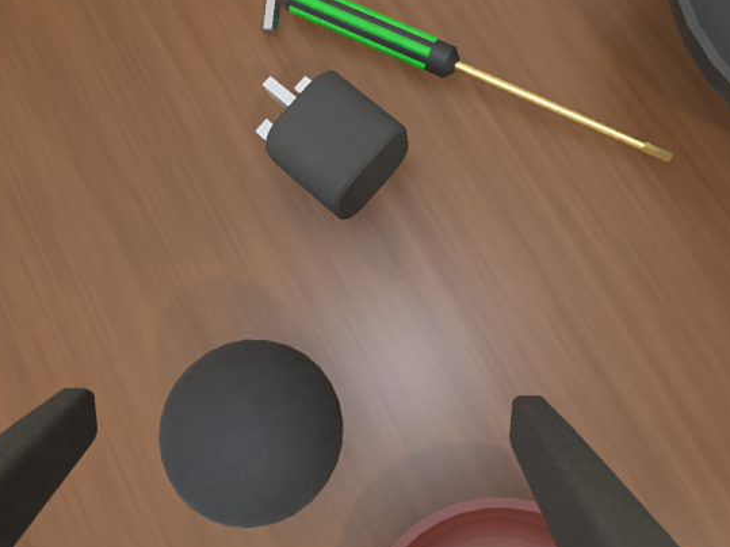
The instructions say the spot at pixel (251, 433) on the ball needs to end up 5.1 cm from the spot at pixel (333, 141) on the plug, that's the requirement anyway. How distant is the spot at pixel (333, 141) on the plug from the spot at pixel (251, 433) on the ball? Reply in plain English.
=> Estimated: 9.4 cm.
